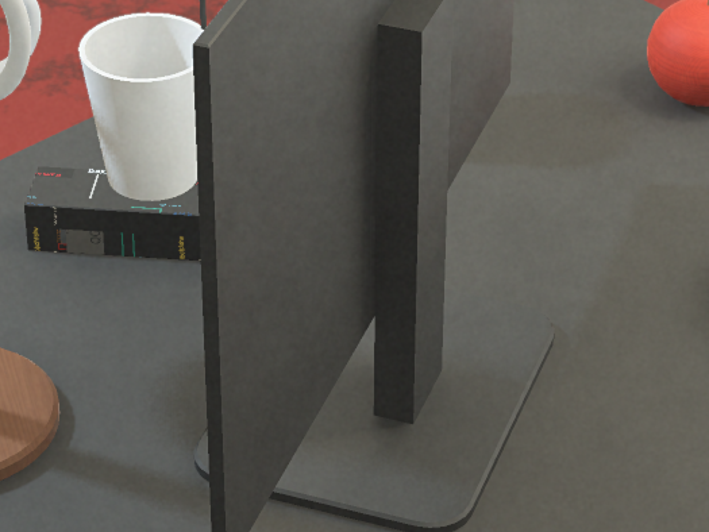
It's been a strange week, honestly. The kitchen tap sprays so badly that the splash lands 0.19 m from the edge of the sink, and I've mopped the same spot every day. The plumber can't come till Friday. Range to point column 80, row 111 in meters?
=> 3.15
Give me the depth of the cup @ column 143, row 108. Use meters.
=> 1.34
